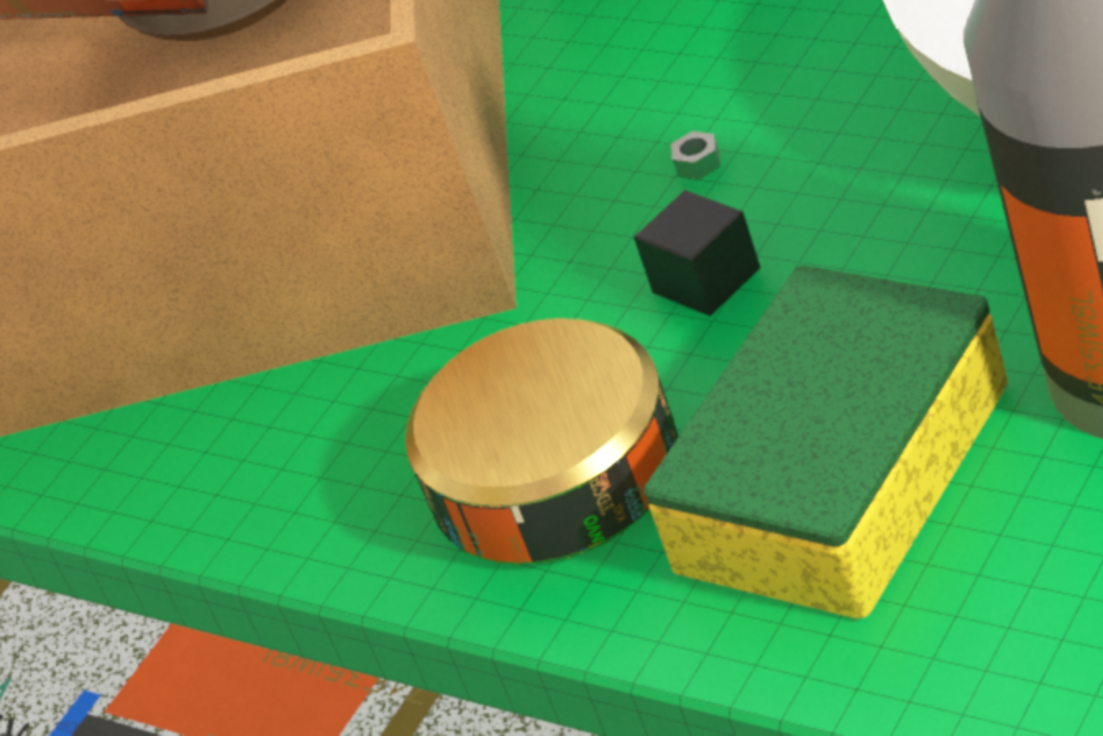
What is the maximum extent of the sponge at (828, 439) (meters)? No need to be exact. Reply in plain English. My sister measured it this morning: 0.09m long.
The overall length of the sponge at (828, 439) works out to 0.09m.

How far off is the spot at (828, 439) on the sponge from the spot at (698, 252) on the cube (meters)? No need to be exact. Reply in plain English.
Taking depth into account, the spot at (698, 252) on the cube and the spot at (828, 439) on the sponge are 0.1m apart.

